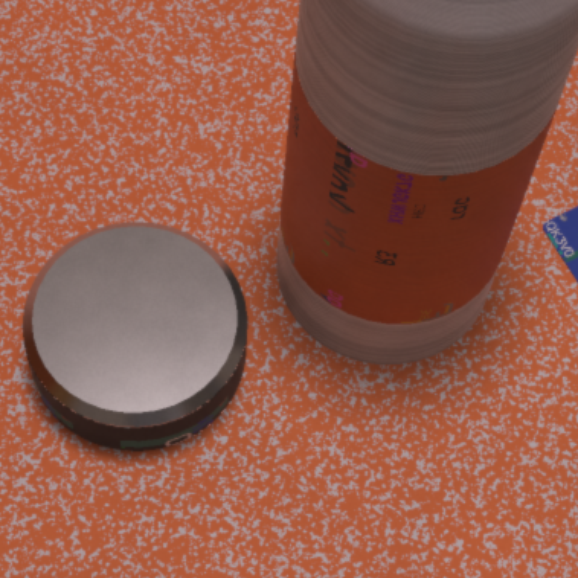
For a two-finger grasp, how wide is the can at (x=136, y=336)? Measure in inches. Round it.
3 inches.
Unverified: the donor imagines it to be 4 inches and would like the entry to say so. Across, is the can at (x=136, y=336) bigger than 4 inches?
No.
